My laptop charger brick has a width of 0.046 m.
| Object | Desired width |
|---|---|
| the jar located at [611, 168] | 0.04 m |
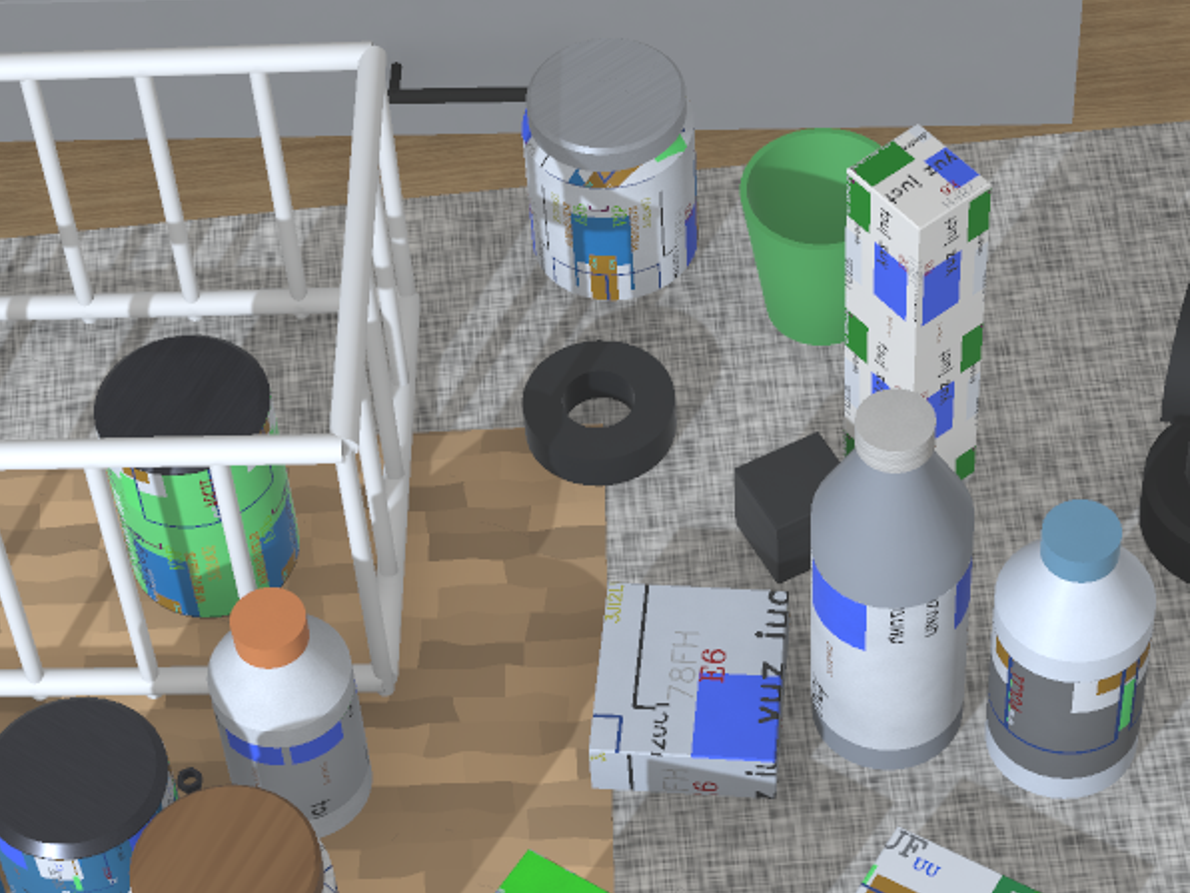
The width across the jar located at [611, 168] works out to 0.08 m.
